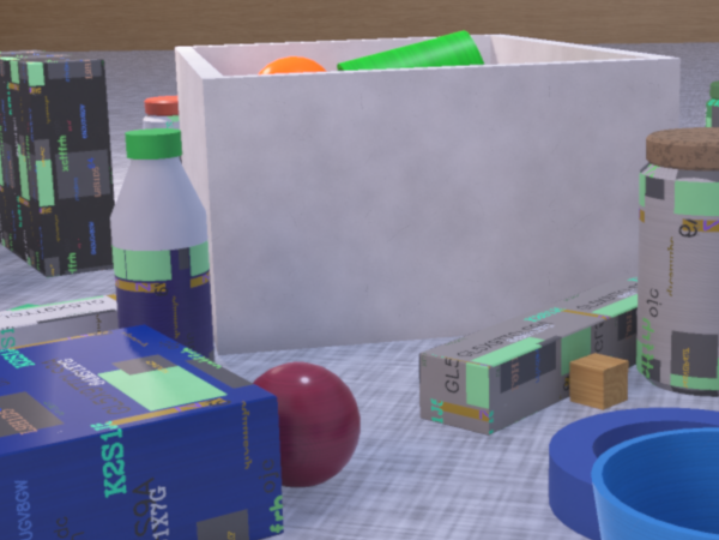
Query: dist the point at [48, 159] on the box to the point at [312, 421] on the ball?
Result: 52.6 cm
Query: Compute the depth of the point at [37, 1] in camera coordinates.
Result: 455.9 cm
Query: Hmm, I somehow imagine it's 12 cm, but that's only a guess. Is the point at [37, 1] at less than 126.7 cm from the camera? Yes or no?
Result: no
